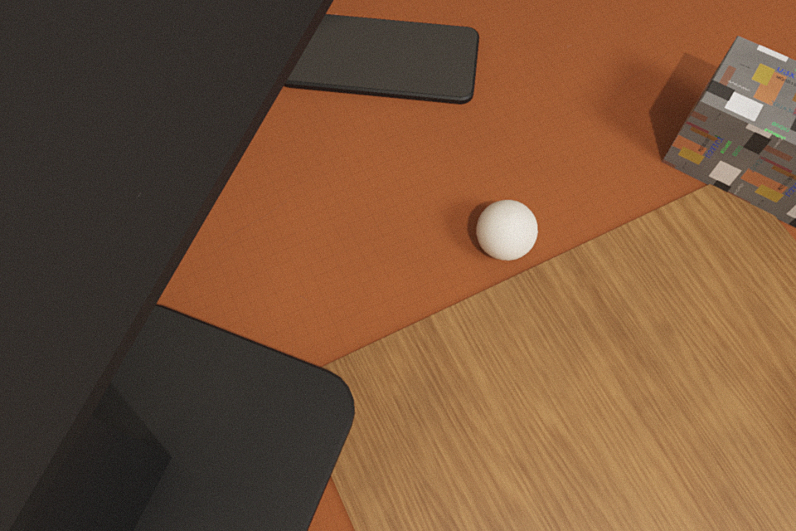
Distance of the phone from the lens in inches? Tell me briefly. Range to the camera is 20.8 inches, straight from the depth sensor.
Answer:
Using the given value, 20.8 inches.
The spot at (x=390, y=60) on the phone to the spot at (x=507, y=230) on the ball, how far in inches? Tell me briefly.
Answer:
I get 7.3 inches.
